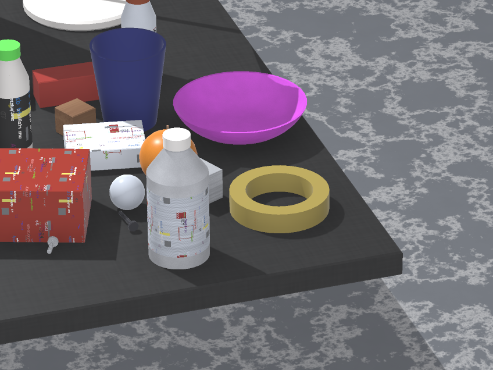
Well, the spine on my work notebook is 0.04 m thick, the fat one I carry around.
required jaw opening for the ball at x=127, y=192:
0.04 m
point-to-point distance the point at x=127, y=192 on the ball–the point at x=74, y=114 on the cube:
0.19 m
